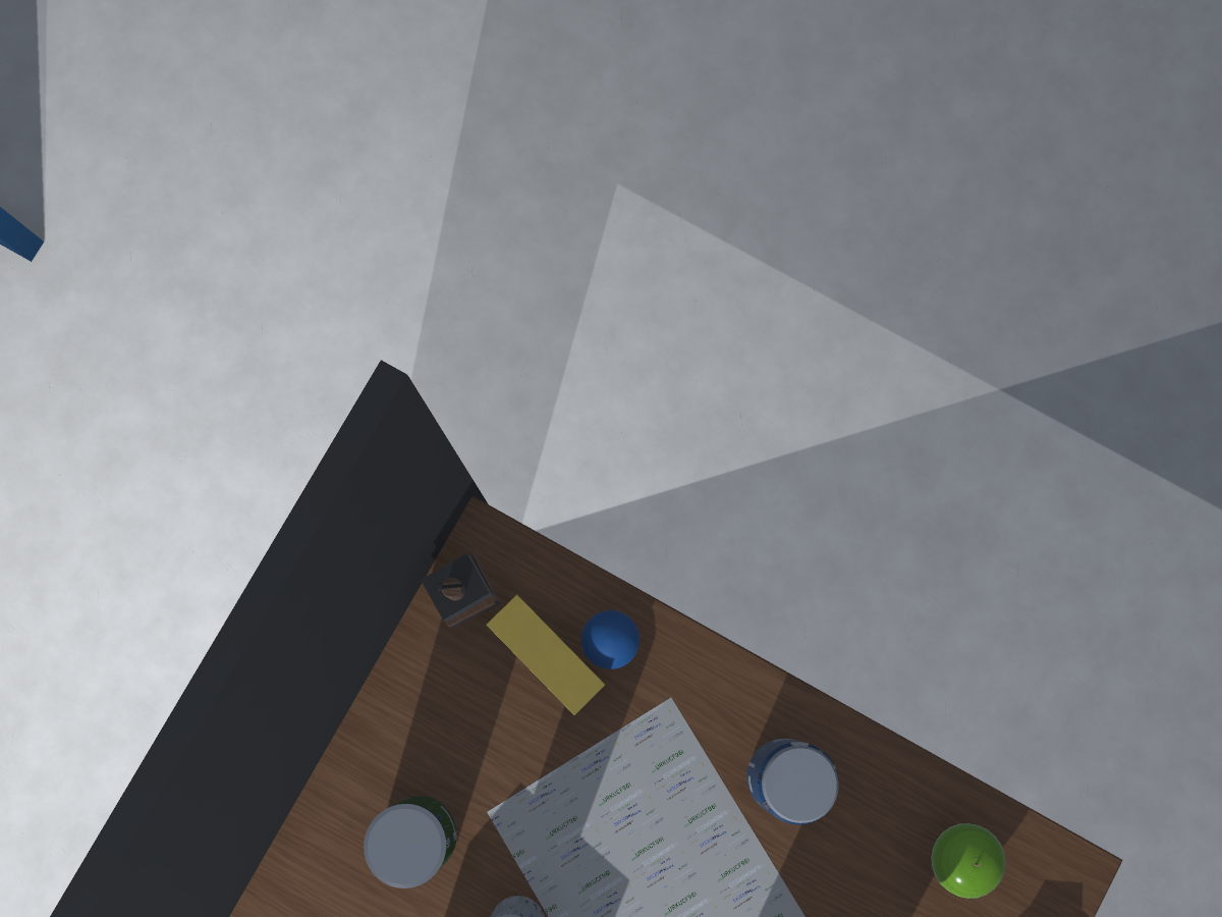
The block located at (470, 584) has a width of 0.05 m.
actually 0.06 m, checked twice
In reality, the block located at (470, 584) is 0.06 m wide.
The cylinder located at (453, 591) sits 1.68 m from the camera.
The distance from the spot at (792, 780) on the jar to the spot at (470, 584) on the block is 0.41 m.
